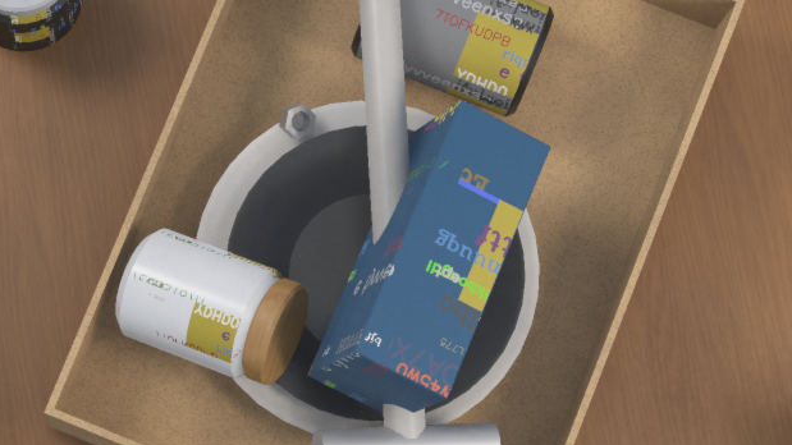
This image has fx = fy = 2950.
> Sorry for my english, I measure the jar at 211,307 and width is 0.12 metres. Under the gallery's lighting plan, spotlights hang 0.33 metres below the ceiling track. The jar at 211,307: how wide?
0.12 metres
